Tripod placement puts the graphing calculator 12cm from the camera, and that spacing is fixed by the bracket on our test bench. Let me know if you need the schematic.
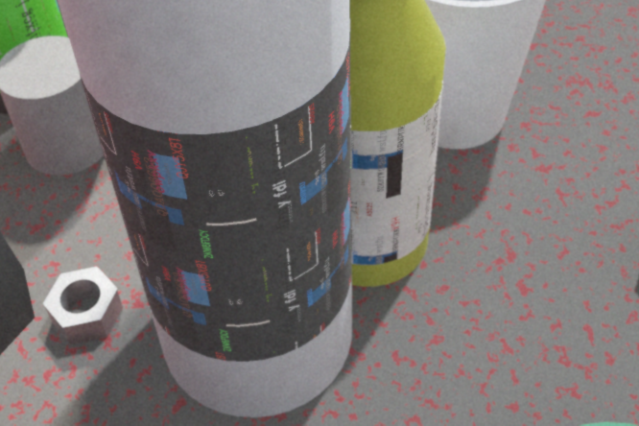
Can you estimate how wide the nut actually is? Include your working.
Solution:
Distance from the camera ≈ 35.3 cm
Endpoints: (48, 312), (119, 298)
Size in pixels = √((119 − 48)² + (312 − 298)²) = 72 px
Focal length ≈ 890 px
Actual size = distance from the camera × size in pixels / focal length = 35.3 × 72 / 890 = 2.9 cm
